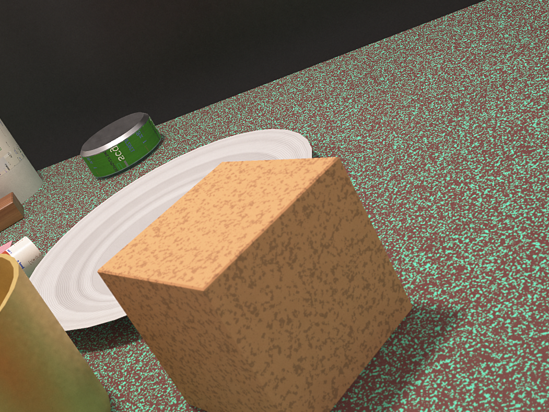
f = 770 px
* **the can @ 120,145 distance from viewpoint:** 0.79 metres
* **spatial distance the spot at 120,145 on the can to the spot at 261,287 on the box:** 0.506 metres
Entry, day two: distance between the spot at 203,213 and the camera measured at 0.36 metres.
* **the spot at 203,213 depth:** 0.36 metres
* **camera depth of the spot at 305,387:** 0.333 metres
